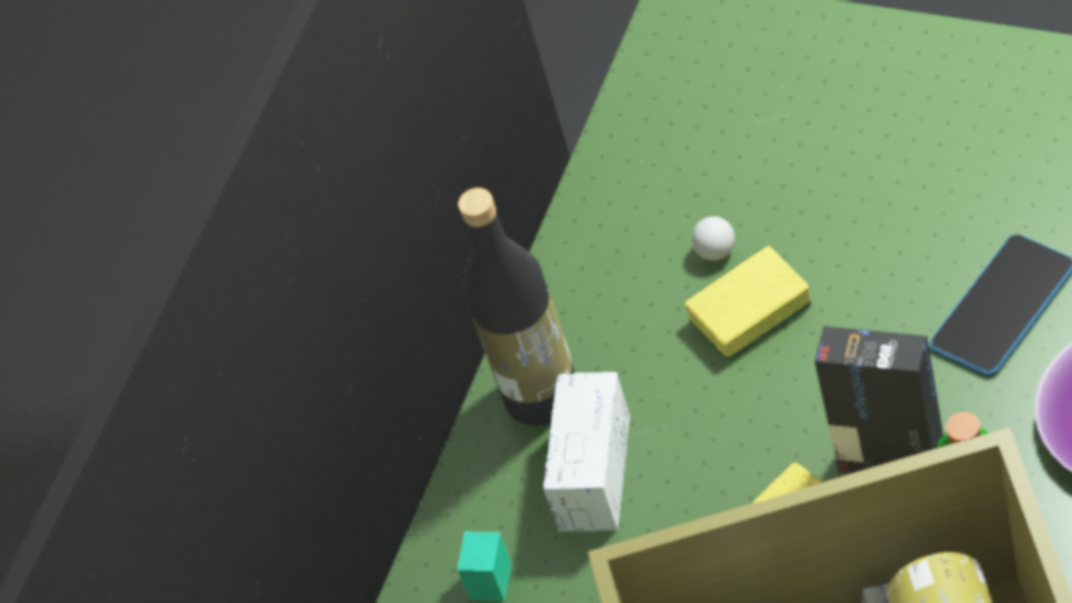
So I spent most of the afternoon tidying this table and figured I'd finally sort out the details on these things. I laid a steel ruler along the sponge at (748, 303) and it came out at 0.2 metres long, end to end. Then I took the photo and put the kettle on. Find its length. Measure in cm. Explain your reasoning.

Real size = 20.0 cm (your figure)
So the length is 20.0 cm.
